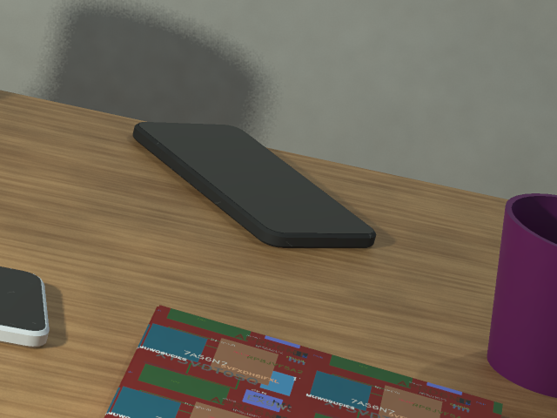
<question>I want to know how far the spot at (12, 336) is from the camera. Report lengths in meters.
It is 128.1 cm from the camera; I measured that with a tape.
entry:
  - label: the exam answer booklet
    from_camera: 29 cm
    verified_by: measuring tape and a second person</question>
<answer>1.281</answer>
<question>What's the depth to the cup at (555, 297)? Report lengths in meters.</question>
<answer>1.371</answer>
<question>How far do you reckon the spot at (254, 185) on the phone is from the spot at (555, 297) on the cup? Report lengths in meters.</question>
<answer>0.246</answer>
